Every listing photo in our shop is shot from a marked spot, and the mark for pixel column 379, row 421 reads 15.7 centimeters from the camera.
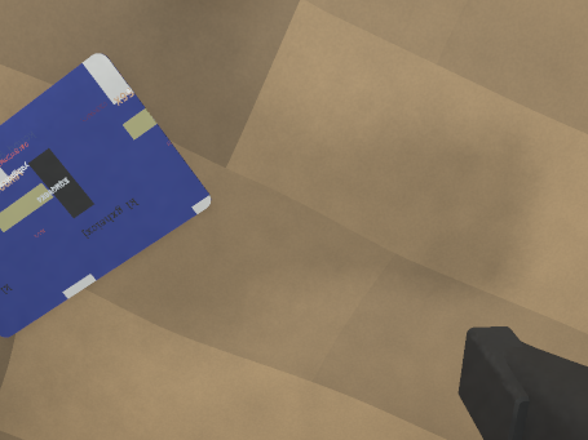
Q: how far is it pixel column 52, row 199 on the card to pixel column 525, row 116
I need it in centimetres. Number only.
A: 11.4
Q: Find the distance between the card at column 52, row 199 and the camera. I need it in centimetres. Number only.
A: 12.8
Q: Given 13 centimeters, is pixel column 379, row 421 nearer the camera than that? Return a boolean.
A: False
